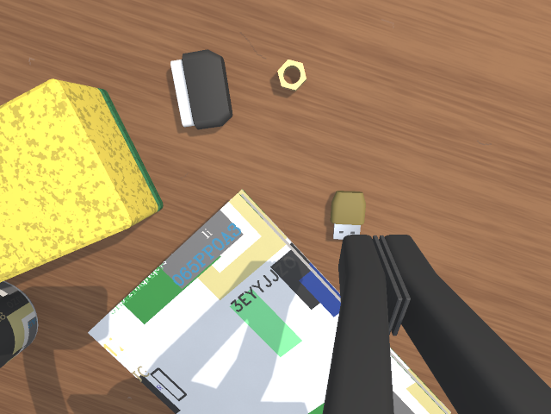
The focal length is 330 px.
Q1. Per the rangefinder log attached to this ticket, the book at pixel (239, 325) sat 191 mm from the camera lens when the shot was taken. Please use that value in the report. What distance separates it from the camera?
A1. 191 mm

